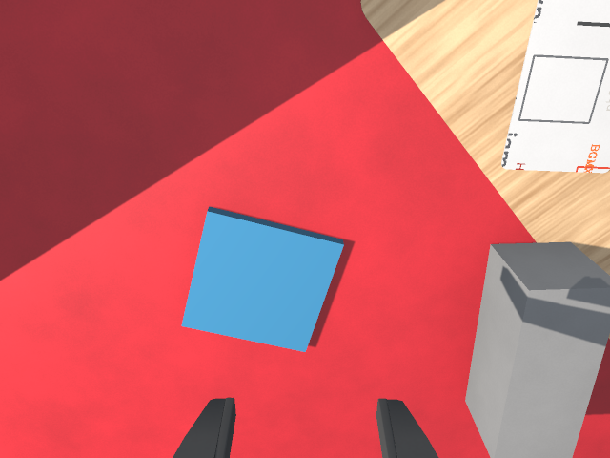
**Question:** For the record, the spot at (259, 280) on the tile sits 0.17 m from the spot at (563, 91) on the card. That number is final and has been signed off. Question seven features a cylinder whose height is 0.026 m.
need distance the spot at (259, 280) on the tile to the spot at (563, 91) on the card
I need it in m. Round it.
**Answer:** 0.17

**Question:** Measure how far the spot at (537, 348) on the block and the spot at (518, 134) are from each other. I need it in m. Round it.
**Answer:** 0.1

